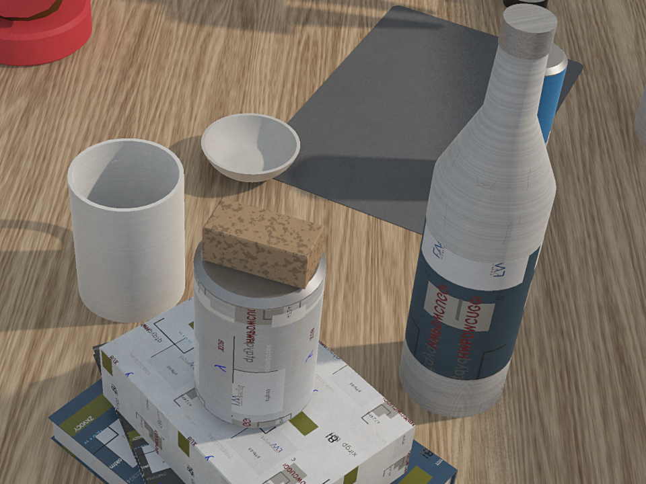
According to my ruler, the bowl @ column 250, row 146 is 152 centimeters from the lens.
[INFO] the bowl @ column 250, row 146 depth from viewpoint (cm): 152
